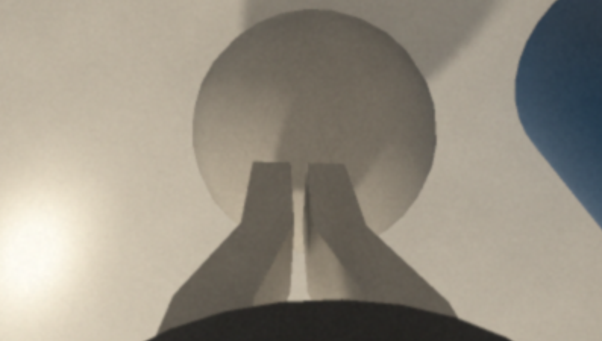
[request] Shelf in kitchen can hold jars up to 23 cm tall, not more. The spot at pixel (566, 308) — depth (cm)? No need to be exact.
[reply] 28 cm.
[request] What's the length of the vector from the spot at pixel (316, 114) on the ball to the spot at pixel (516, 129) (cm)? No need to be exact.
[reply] 10 cm.
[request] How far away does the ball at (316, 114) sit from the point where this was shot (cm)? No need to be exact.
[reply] 16 cm.
